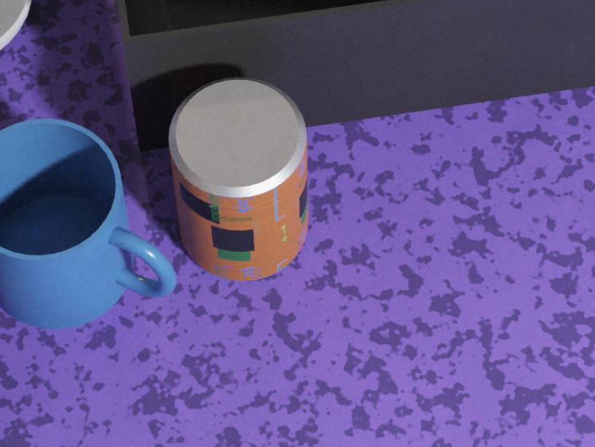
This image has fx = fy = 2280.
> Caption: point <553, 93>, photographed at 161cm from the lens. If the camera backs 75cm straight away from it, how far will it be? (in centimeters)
236cm
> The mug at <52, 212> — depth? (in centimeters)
157cm
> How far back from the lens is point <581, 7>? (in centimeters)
152cm
